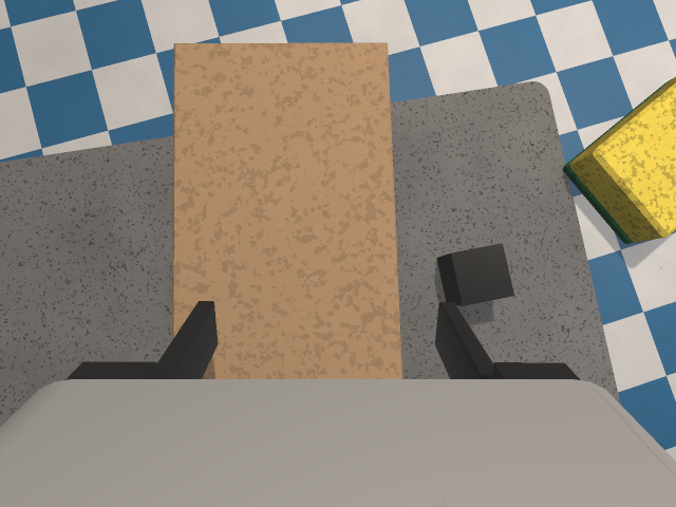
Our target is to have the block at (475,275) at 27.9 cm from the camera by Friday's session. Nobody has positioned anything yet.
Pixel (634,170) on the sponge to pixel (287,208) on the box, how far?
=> 17.3 cm
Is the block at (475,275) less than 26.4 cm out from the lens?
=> yes
